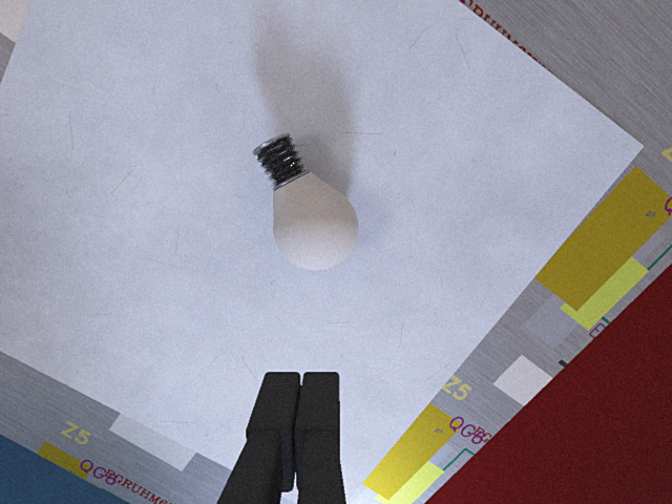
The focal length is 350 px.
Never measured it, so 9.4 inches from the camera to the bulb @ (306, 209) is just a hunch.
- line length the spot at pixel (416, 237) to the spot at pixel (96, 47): 9.4 inches
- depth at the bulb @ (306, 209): 7.7 inches
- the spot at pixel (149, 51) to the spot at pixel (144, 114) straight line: 1.5 inches
